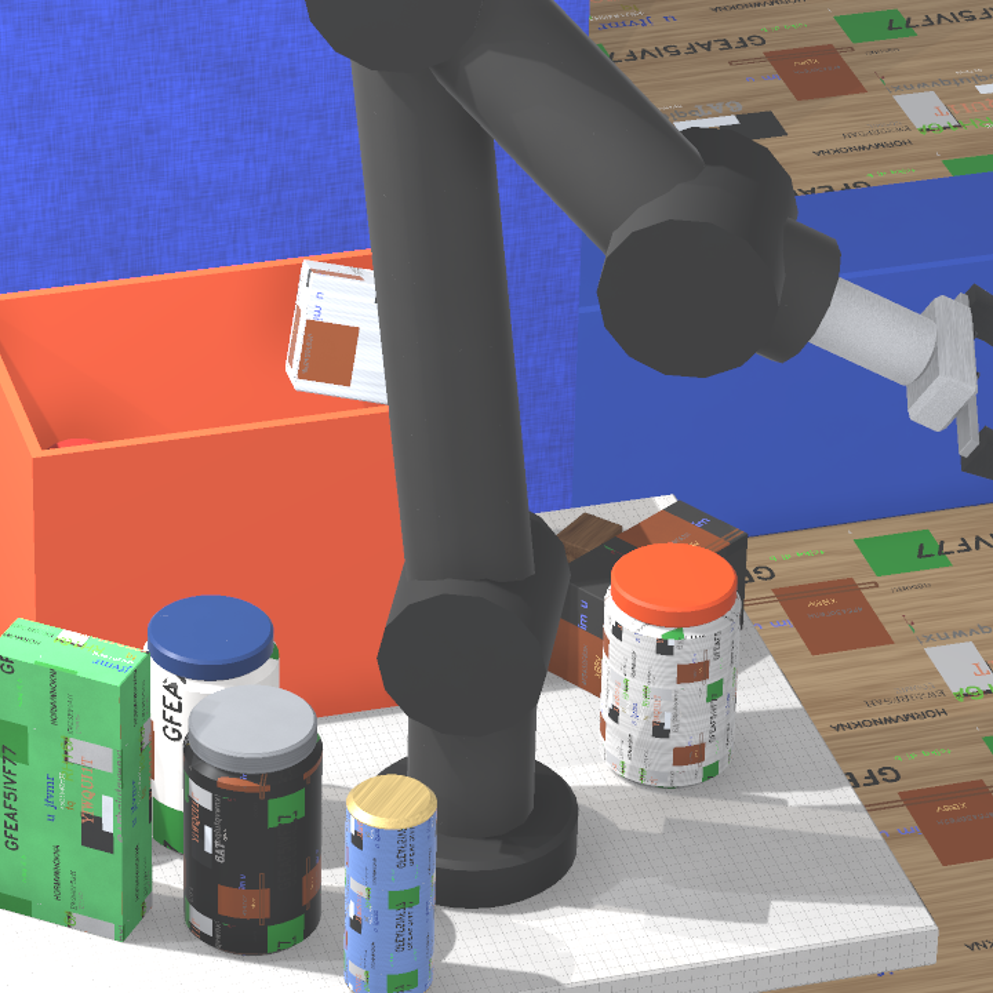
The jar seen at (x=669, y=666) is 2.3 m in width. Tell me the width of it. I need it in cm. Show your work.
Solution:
2.3 m can't be right, so I'll go by the picture.
Distance from the camera ≈ 359.9 cm
Edge pixels: (603, 663), (737, 668)
Size in the image = √((737 - 603)² + (668 - 663)²) = 134 px
Focal length ≈ 5820 px
Actual size = distance from the camera · size in the image / focal length = 359.9 · 134 / 5820 = 8.3 cm
